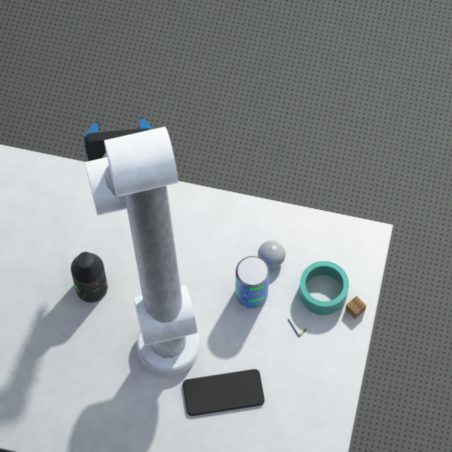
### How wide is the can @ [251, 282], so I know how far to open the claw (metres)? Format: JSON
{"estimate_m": 0.06}

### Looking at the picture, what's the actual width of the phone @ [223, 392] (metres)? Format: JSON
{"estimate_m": 0.07}

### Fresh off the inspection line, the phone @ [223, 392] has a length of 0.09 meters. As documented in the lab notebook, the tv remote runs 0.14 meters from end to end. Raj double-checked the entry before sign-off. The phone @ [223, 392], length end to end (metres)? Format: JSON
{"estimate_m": 0.09}

